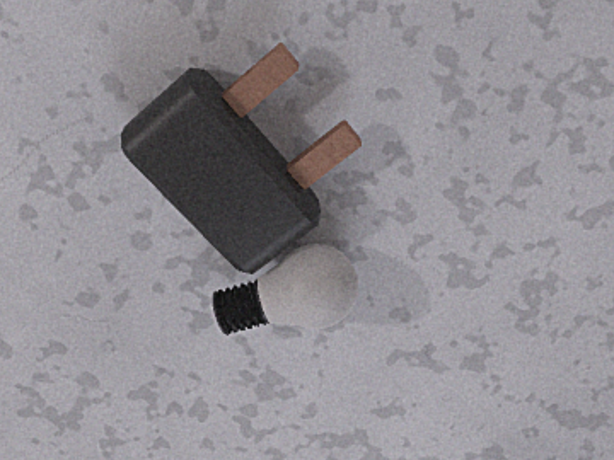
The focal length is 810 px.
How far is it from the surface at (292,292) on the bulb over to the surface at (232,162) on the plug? 34 millimeters
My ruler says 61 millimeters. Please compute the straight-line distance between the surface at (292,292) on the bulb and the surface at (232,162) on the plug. 61 millimeters
